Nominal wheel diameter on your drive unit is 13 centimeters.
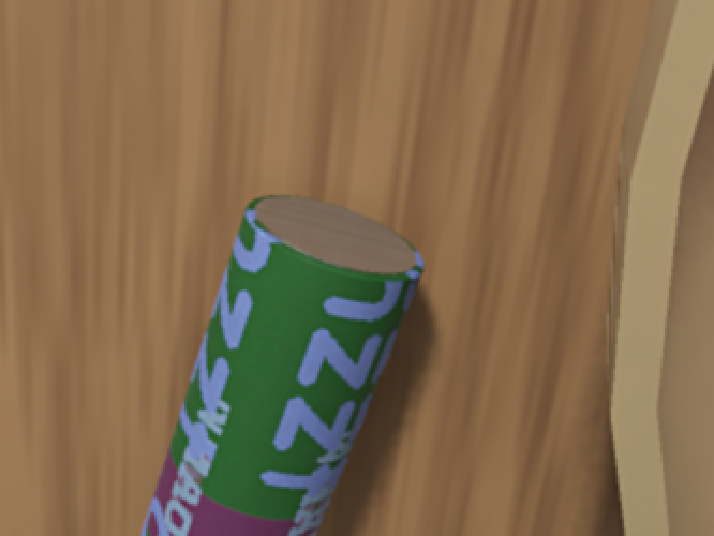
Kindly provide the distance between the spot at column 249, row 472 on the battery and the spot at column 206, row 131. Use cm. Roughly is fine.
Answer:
About 3 centimeters
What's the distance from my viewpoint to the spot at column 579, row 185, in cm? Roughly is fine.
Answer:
About 12 centimeters
